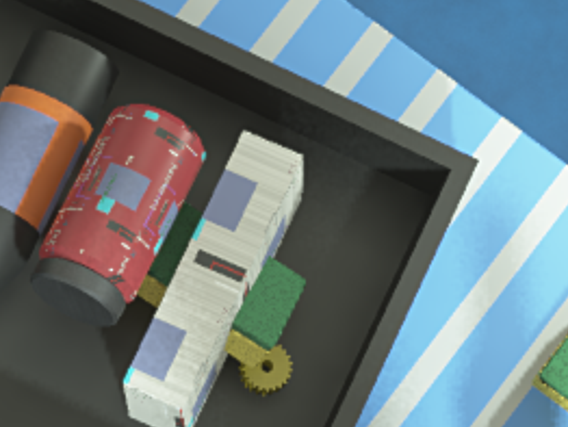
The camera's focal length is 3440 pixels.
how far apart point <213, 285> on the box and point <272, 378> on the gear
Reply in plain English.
That's roughly 0.1 meters.
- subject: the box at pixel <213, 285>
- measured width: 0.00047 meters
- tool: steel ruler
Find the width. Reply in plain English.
That 0.00047 meters doesn't fit this picture. I'd estimate 0.04 meters.
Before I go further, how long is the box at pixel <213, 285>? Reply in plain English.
I'd put the box at pixel <213, 285> at 0.19 meters.
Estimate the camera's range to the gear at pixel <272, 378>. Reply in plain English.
Estimated at 2.13 meters.
